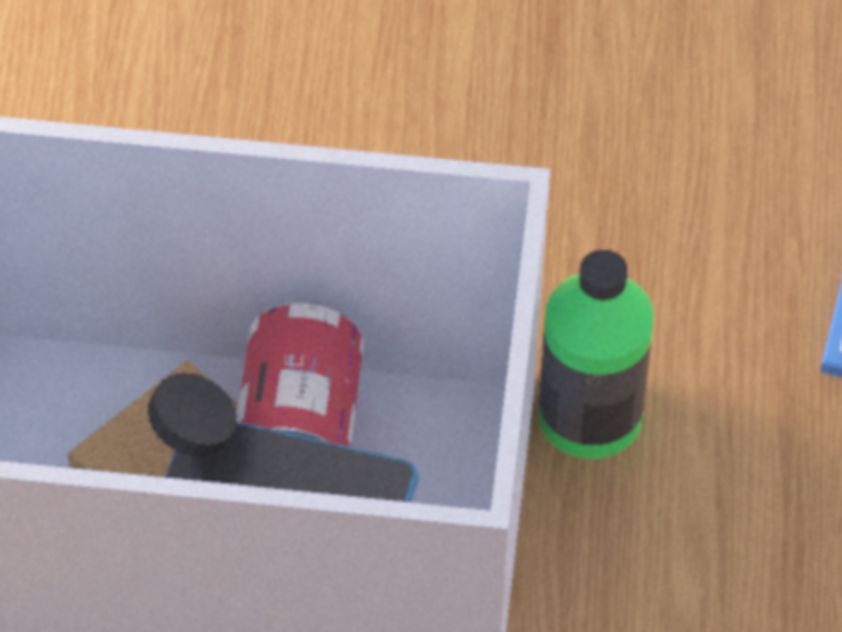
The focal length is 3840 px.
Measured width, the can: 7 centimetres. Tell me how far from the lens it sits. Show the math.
Real size = 7.0 cm (from the question)
Opposite edges: (246, 361), (359, 379)
Apparent size = sqrt((359 - 246)^2 + (379 - 361)^2) = 114 px
Depth = focal length * real size / apparent size = 3840 * 7.0 / 114 = 235.8 cm
